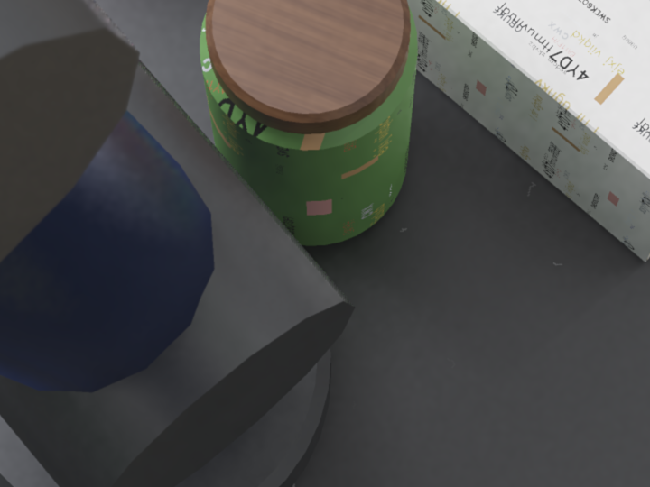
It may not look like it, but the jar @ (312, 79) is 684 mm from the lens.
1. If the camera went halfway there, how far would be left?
That would be 342 mm.
